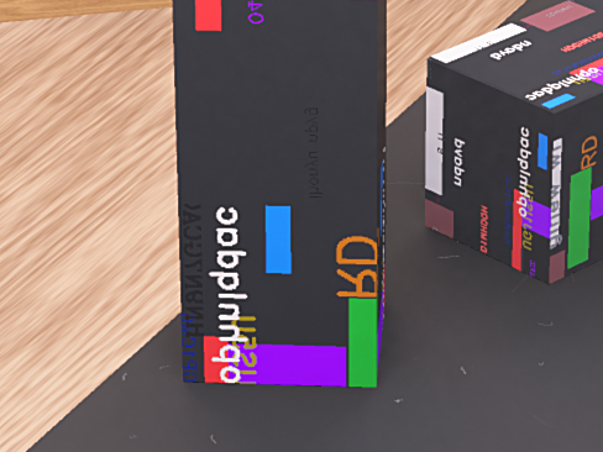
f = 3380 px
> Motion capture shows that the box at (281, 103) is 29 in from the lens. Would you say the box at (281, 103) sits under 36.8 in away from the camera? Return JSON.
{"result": true}
